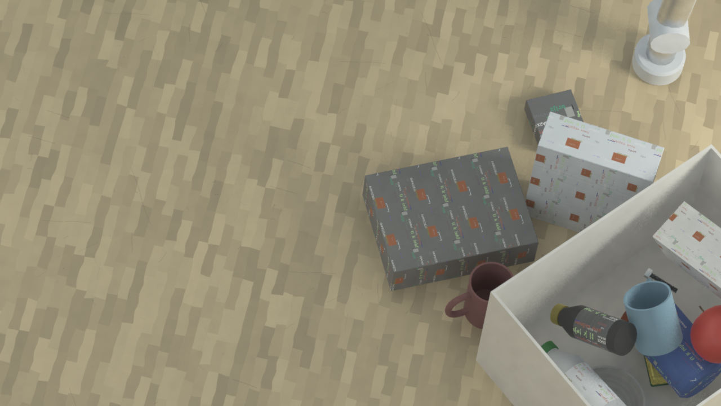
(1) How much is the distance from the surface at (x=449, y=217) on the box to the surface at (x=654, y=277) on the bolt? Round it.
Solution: 0.3 m
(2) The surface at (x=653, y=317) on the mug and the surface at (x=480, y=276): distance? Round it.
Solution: 0.3 m
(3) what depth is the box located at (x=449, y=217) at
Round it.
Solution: 4.2 m
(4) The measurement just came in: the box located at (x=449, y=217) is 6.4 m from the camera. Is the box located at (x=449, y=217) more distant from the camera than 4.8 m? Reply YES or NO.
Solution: YES
